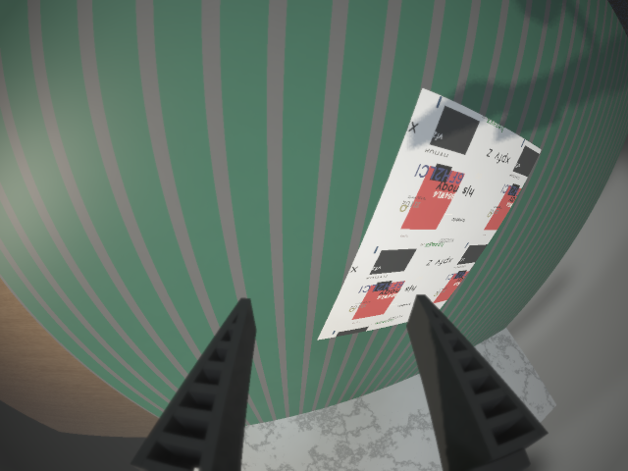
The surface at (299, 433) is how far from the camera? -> Close to 56 centimetres.
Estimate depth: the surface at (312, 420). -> I'd say 58.9 centimetres.
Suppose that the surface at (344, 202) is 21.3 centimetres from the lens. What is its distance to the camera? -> No need to estimate: it's 21.3 centimetres.
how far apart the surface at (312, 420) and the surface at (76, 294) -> I get 65.5 centimetres.
